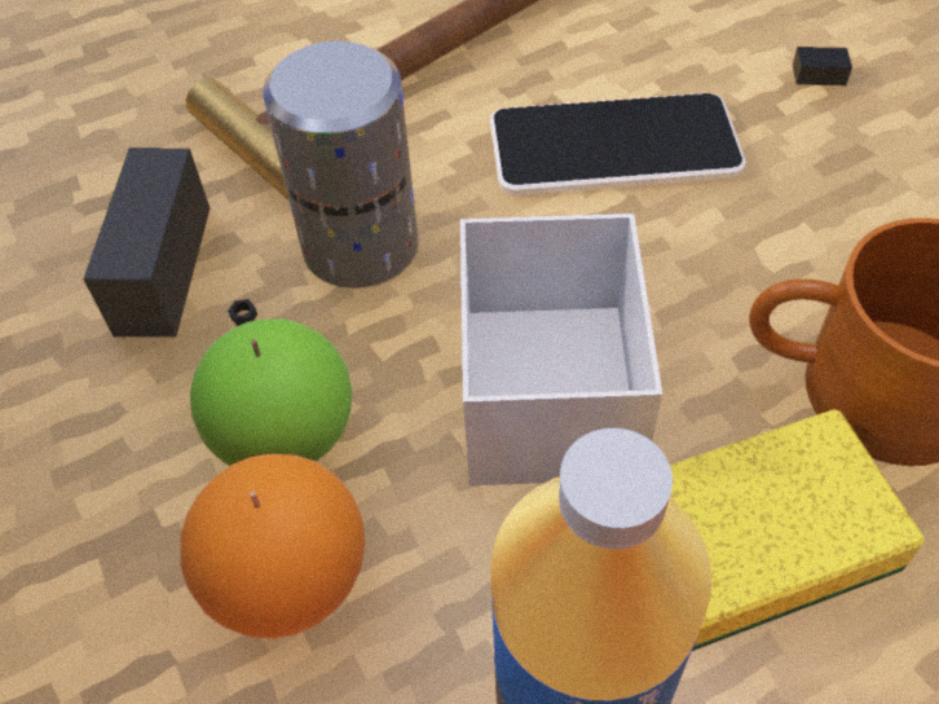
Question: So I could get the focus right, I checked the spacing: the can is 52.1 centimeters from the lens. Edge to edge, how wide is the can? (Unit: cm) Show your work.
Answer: Depth ≈ 52.1 cm (your figure)
Edge pixels: (285, 179), (408, 149)
Size in the image = √((408 - 285)² + (179 - 149)²) = 127 px
Focal length ≈ 1020 px
Physical size = depth × size in the image / focal length = 52.1 × 127 / 1020 = 6.5 cm
